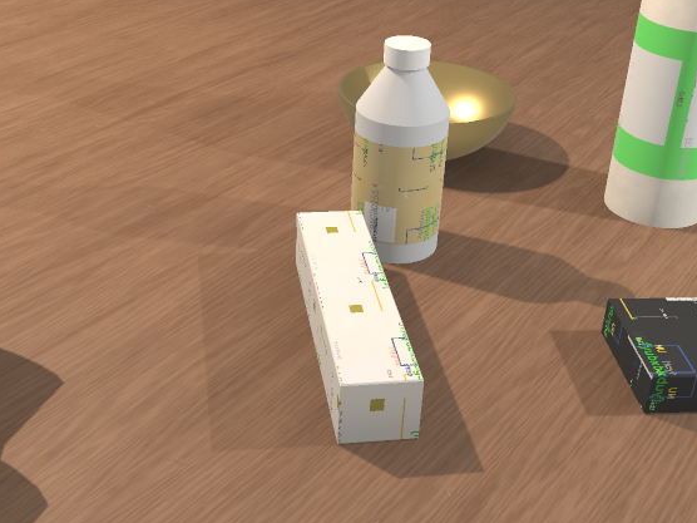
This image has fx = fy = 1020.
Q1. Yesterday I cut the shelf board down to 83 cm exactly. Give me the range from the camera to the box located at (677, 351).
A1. 58.4 cm

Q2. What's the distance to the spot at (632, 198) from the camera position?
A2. 77 cm

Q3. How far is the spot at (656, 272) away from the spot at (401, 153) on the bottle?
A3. 20.1 cm

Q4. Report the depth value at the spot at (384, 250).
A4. 70.3 cm

